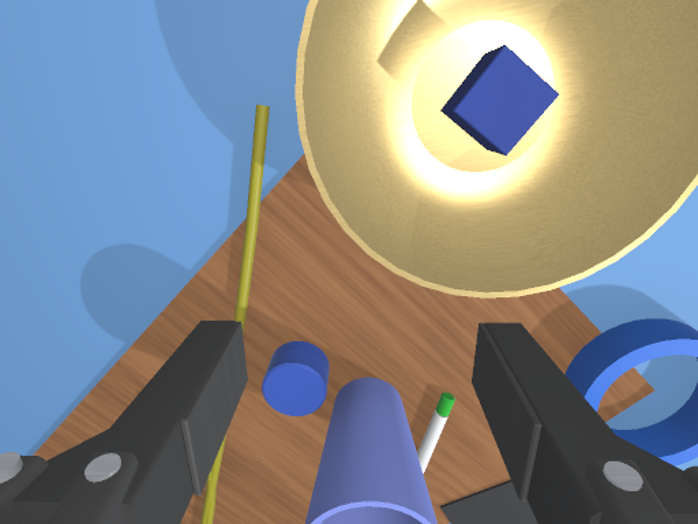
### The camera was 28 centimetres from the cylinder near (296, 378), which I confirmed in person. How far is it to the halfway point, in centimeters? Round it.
14

